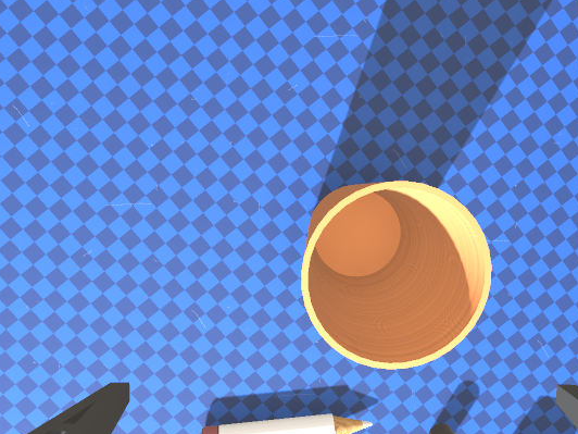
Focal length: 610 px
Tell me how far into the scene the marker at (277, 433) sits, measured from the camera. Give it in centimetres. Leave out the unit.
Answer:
39
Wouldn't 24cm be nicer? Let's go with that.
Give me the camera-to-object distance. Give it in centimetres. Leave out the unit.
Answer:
39
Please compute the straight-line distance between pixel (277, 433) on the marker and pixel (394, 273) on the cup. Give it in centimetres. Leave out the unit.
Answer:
13
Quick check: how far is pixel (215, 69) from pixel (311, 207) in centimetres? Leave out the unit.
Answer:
10
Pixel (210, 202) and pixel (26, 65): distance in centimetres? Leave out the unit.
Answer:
13
